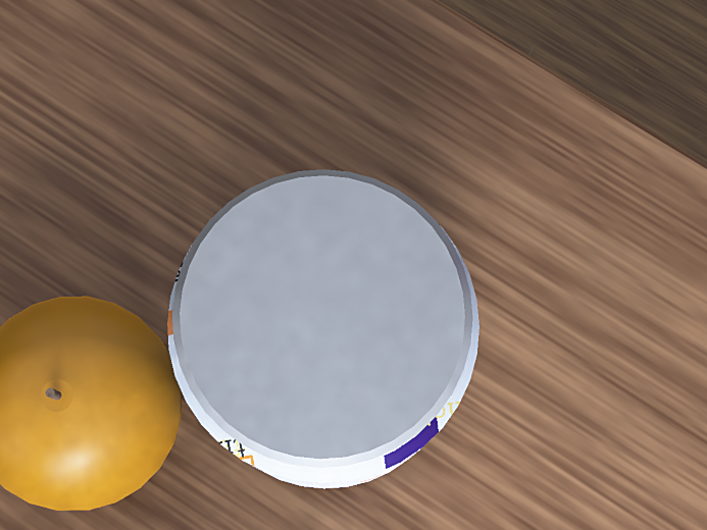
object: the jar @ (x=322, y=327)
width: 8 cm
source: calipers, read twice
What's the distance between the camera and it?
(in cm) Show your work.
Actual size = 8.0 cm (your figure)
Edges: (212, 217), (432, 436)
Size in pixels = √((432 − 212)² + (436 − 217)²) = 310 px
Focal length ≈ 1550 px
Depth = focal length × actual size ÷ size in pixels = 1550 × 8.0 ÷ 310 = 40.0 cm
